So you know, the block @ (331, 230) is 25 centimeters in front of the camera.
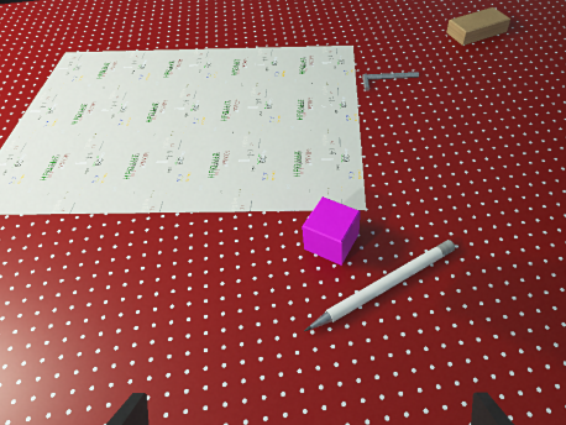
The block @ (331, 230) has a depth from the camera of 25 centimeters.
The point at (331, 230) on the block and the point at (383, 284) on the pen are 4.1 centimeters apart.
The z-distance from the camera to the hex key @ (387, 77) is 36.6 centimeters.
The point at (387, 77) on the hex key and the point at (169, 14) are 24.6 centimeters apart.
